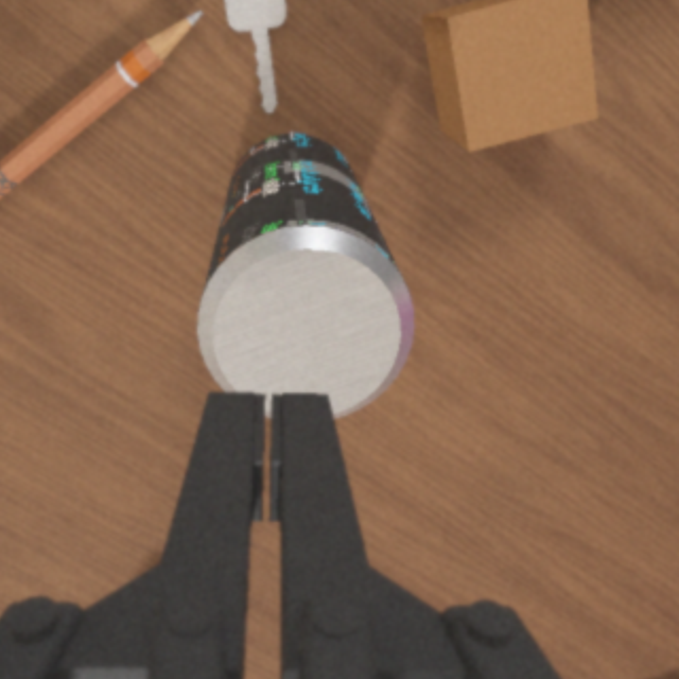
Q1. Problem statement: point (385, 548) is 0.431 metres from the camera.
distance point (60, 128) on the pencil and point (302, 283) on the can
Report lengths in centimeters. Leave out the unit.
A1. 17.6

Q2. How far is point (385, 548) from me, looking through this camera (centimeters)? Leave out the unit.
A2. 43.1

